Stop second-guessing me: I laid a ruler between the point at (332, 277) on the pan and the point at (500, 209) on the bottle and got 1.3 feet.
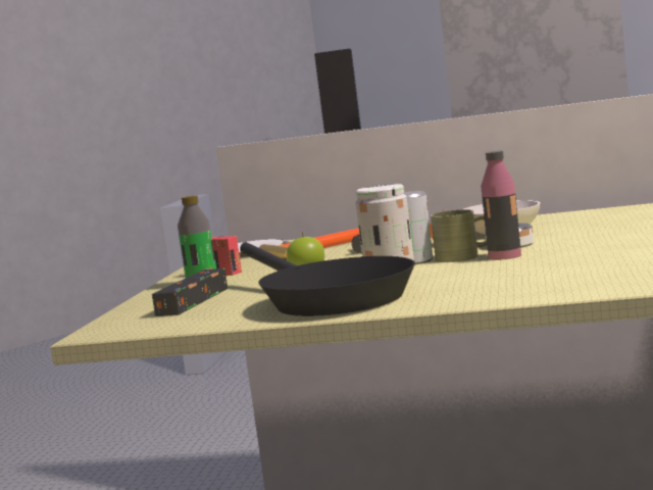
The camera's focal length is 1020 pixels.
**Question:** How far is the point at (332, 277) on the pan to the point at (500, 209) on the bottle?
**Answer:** Taking depth into account, the point at (332, 277) on the pan and the point at (500, 209) on the bottle are 1.3 feet apart.

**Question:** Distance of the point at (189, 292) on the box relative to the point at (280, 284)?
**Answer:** The segment joining the point at (189, 292) on the box and the point at (280, 284) has a length of 0.6 feet.

